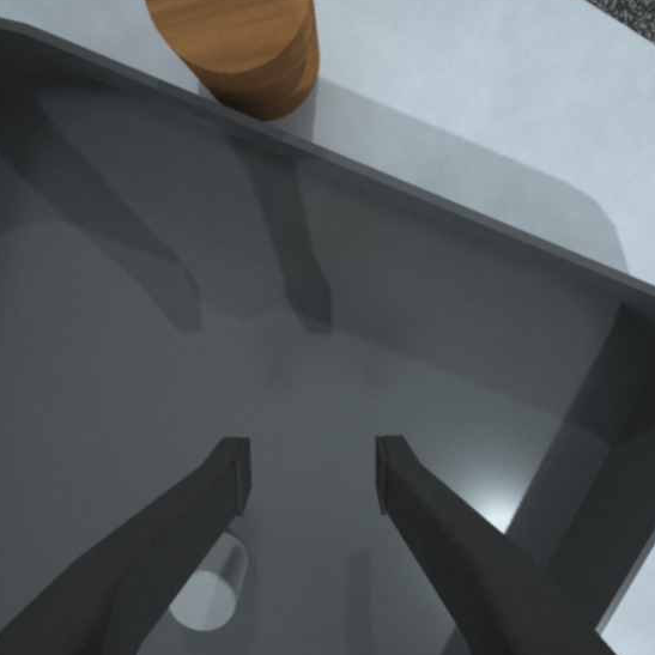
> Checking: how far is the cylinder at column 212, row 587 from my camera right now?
7.6 inches
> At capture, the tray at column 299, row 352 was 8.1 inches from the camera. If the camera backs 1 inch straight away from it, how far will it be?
9.1 inches
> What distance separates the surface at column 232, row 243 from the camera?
7.8 inches
